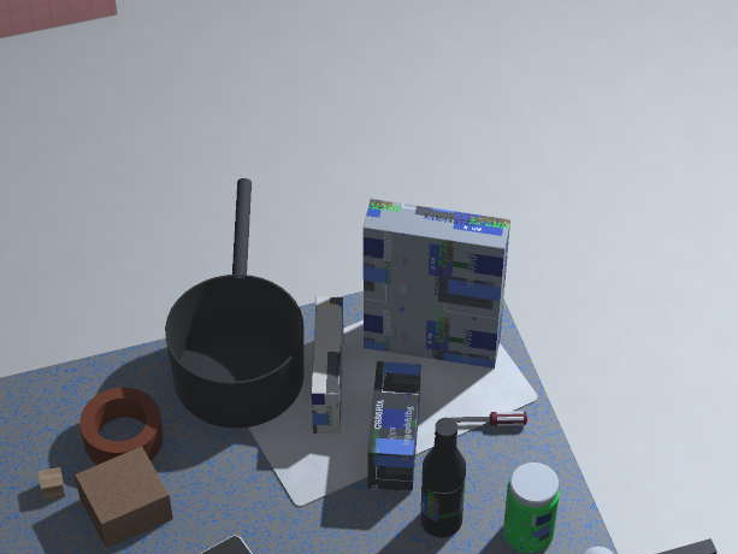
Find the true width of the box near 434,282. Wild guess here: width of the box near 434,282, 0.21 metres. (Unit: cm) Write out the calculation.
Depth ≈ 280.7 cm
Edge pixels: (364, 273), (504, 294)
Apparent size = √((504 - 364)² + (294 - 273)²) = 142 px
Focal length ≈ 1960 px
True size = depth · apparent size / focal length = 280.7 · 142 / 1960 = 20.3 cm
